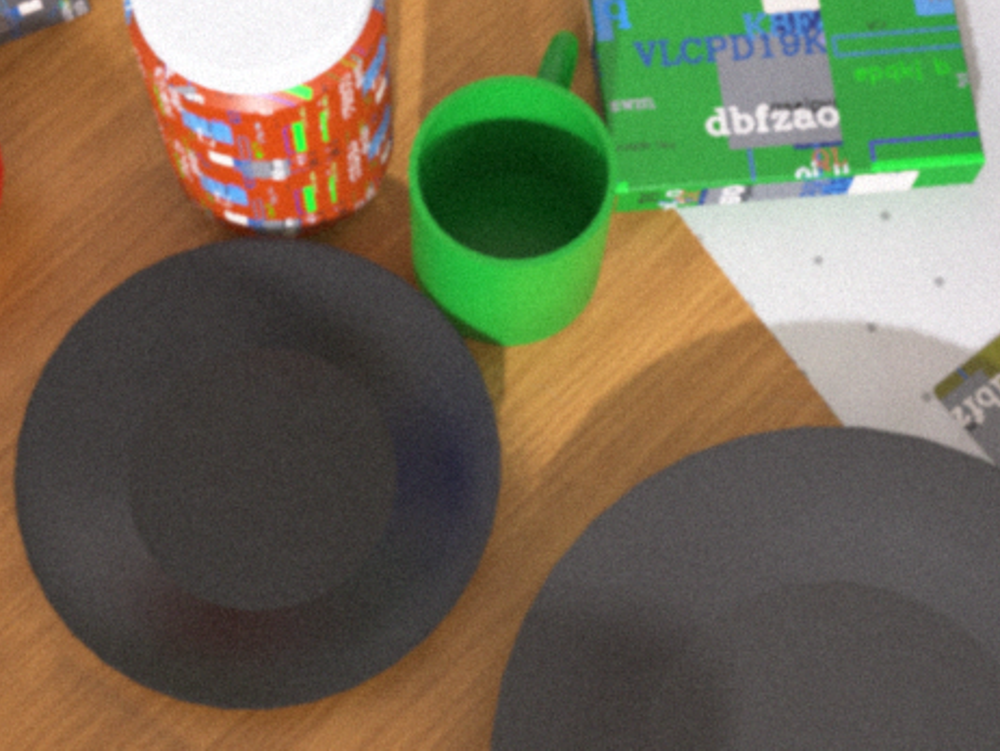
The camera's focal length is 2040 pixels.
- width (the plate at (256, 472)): 0.18m.
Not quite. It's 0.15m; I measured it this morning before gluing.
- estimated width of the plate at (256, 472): 0.15m.
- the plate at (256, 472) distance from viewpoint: 0.65m.
